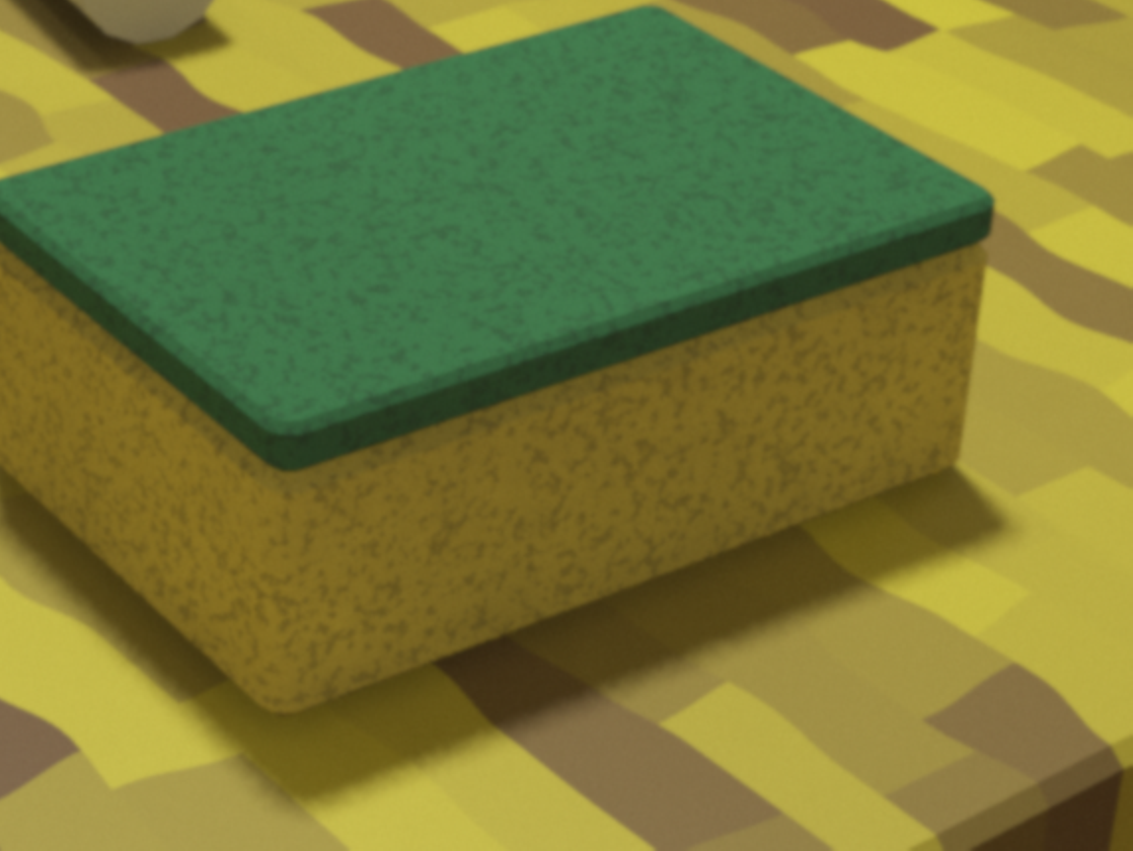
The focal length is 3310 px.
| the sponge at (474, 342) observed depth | 0.345 m |
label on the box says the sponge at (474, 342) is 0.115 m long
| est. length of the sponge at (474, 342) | 0.115 m |
